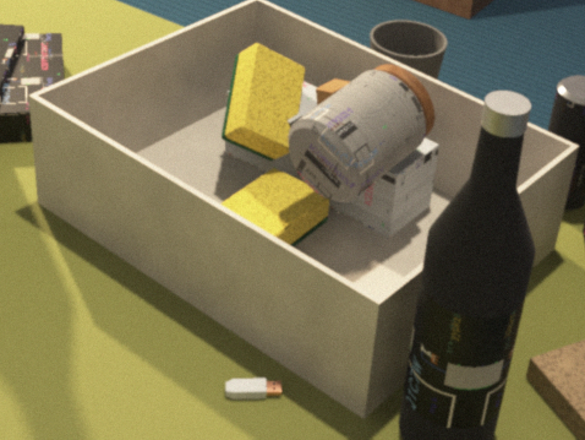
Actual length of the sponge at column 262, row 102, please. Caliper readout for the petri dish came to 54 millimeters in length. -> Somewhere around 102 millimeters.
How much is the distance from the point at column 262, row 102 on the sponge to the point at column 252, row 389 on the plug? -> I'd say 302 millimeters.
